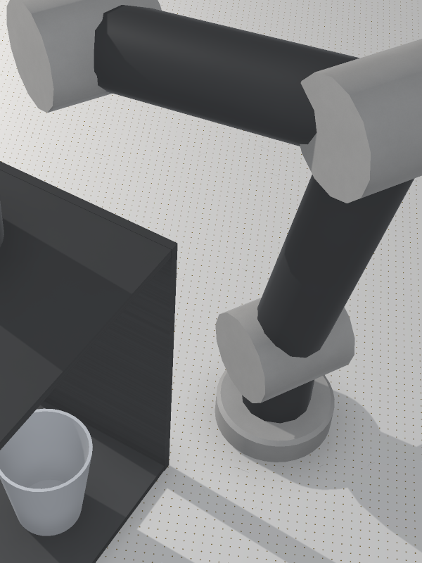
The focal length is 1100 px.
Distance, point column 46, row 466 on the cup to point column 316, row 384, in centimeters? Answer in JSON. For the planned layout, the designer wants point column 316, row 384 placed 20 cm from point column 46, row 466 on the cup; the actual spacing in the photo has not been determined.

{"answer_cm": 28}

